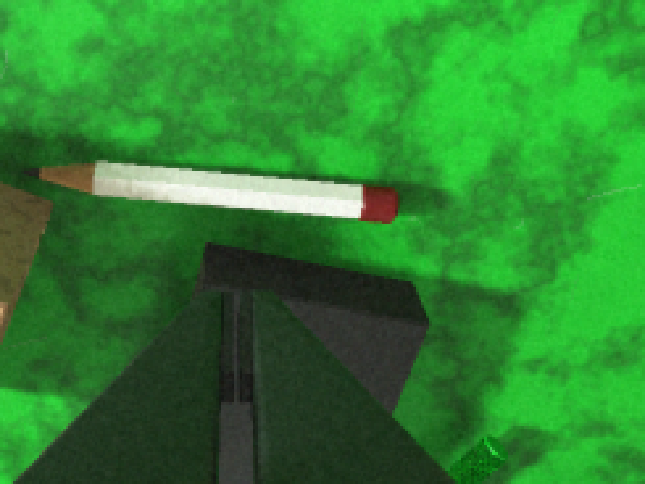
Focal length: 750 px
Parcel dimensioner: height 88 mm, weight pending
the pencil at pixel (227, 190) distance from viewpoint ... 205 mm
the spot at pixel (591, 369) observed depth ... 263 mm
